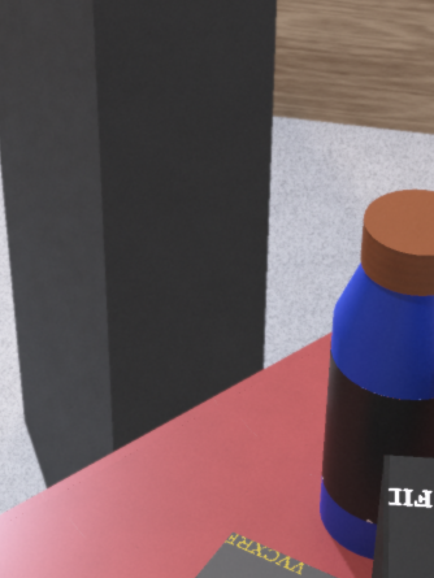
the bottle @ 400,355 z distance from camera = 0.42m
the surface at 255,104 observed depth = 1.42m
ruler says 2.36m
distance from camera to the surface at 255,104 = 2.36m
